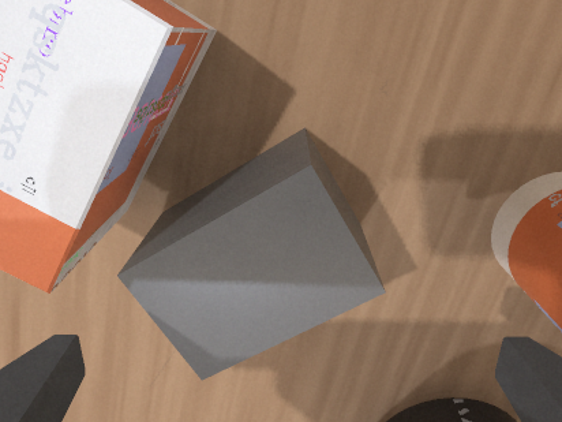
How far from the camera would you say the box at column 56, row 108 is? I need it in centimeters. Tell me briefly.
Maybe 10.1 cm.
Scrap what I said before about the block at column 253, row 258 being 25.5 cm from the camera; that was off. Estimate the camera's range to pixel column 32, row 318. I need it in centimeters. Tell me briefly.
19.5 cm, roughly.
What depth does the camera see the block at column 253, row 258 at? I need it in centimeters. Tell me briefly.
Roughly 12.7 cm from the viewpoint.
